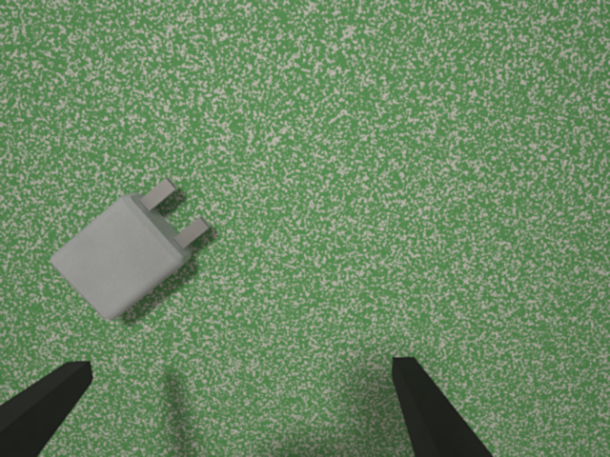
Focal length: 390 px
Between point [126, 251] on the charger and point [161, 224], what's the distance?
1.9 centimeters
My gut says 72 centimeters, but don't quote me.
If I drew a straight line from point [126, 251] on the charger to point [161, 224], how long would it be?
1.9 centimeters
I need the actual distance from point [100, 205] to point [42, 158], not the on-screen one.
3.2 centimeters
